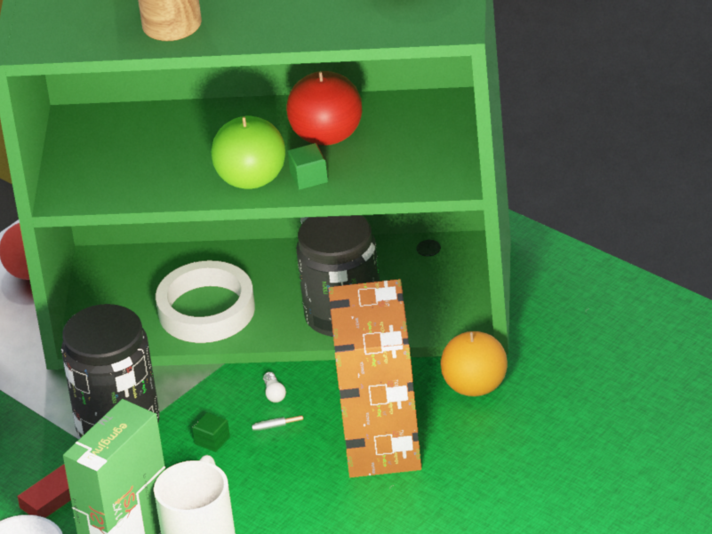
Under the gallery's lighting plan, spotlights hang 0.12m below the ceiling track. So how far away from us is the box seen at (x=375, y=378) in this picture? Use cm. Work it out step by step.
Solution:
Physical size ≈ 18.7 cm
Endpoints: (364, 284), (385, 473)
Apparent size = √((385 − 364)² + (473 − 284)²) = 190 px
Focal length ≈ 3800 px
Depth = focal length × physical size / apparent size = 3800 × 18.7 / 190 = 374.0 cm
